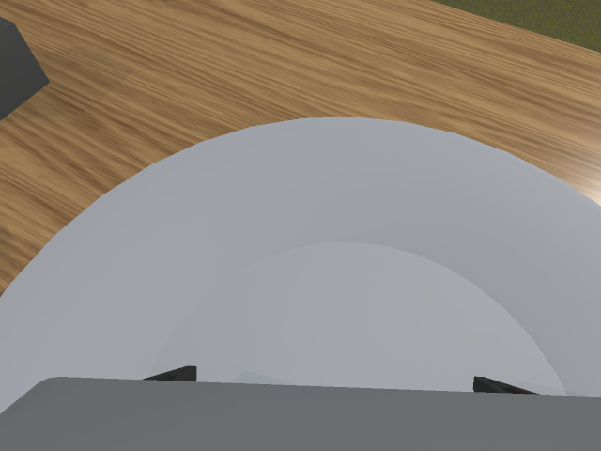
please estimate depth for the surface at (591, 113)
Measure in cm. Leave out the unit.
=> 21
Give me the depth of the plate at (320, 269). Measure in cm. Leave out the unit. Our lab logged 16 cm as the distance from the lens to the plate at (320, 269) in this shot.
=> 16
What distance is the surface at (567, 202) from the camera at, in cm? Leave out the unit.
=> 16.1
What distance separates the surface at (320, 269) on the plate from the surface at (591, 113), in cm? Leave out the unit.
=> 15.3
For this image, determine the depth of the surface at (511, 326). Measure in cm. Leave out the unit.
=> 15
